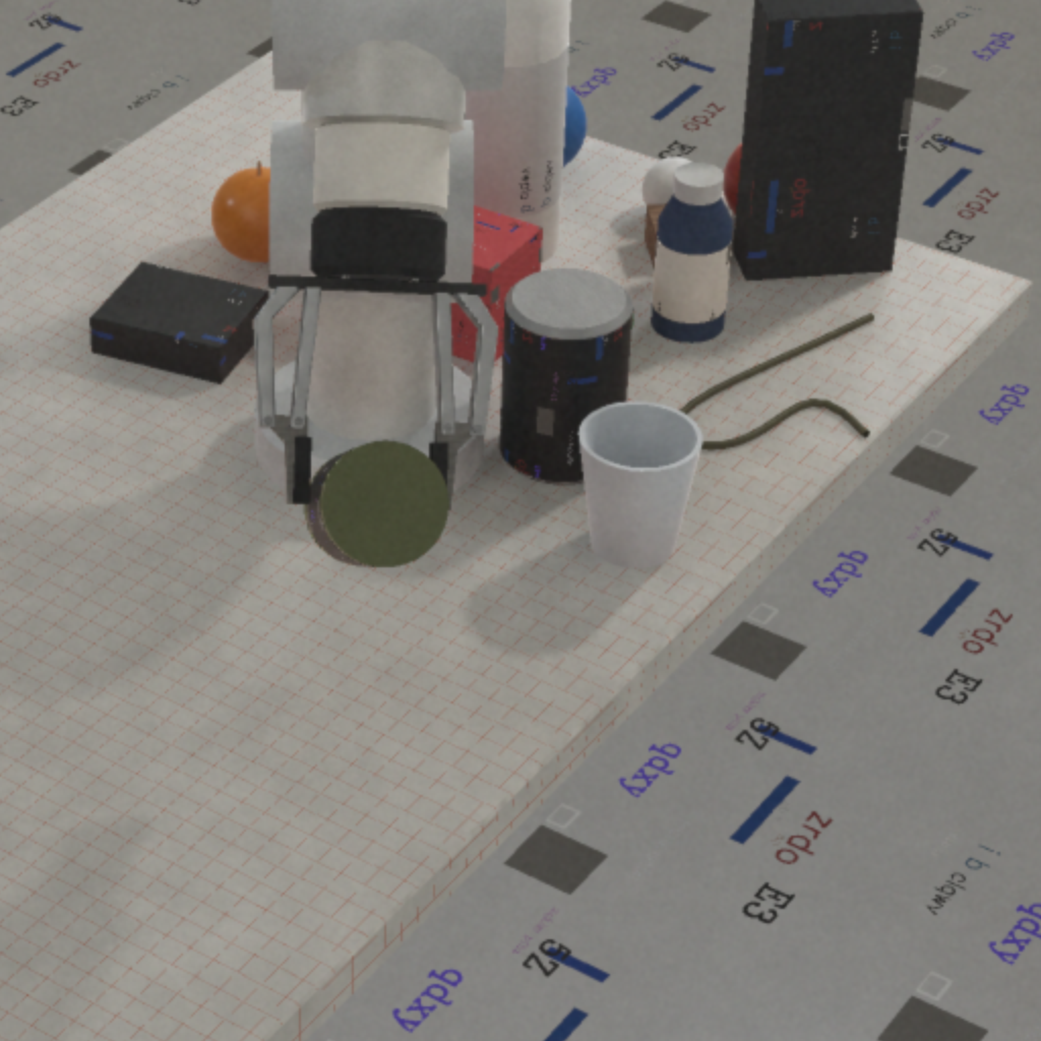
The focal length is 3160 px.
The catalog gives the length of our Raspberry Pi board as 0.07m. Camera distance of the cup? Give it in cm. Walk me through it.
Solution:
Physical span: about 9.5 cm
Opposite edges: (641, 401), (641, 566)
Span in pixels = 566 - 401 = 165 px
Distance from the camera = focal length * physical span / span in pixels = 3160 * 9.5 / 165 = 181.9 cm
